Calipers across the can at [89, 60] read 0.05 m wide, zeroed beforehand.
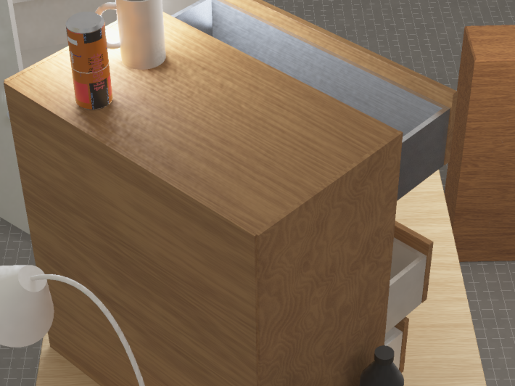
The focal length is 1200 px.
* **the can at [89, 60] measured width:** 0.05 m
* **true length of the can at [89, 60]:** 0.13 m
